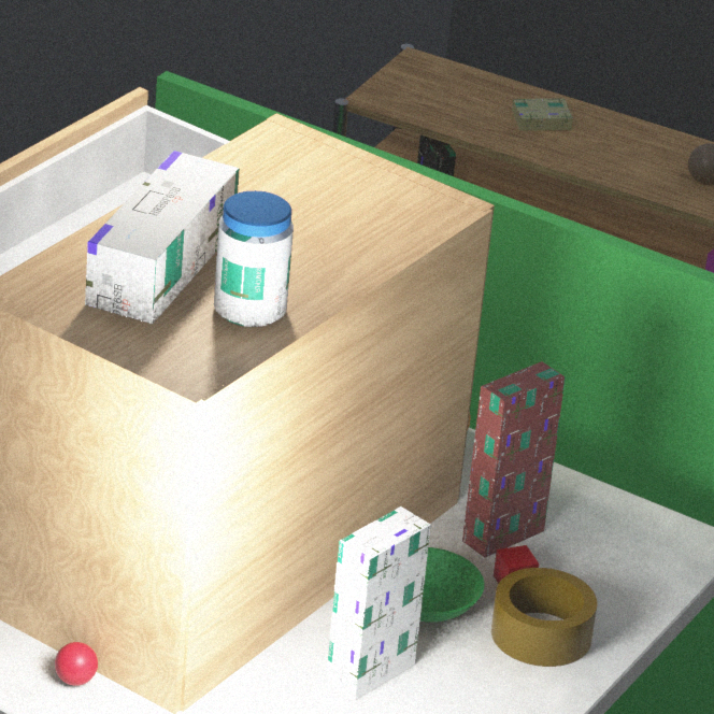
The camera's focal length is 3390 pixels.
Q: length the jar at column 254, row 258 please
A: Around 0.13 meters.
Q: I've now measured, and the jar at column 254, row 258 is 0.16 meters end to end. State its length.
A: 0.16 meters.
